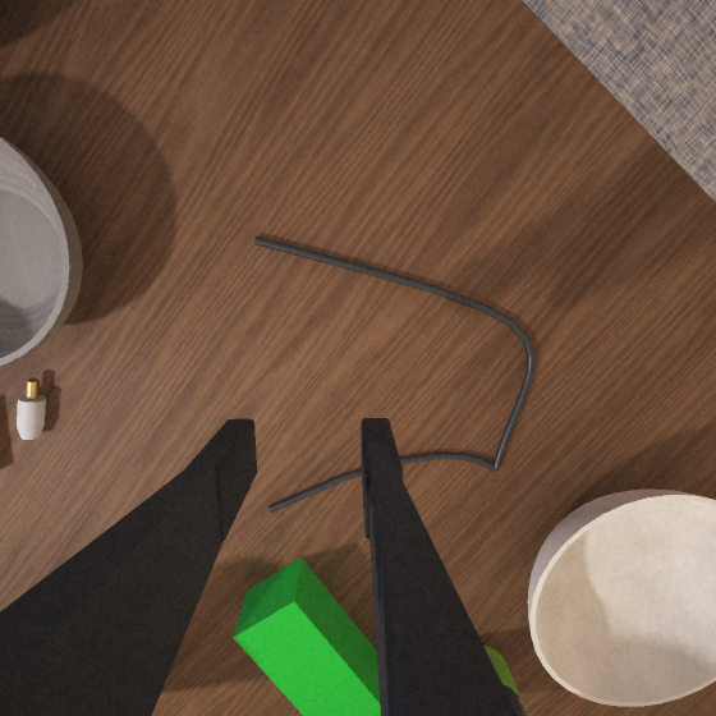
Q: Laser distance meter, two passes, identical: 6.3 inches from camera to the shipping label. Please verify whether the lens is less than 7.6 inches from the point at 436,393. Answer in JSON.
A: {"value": false}
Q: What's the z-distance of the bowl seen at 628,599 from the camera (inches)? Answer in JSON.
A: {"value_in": 10.2}
